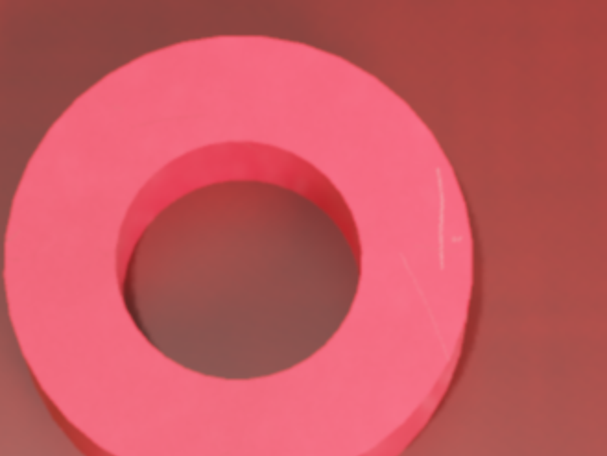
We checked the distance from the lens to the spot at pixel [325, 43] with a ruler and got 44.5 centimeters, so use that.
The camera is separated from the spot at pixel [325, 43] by 44.5 centimeters.
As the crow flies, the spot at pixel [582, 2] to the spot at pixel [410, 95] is 2.2 centimeters.
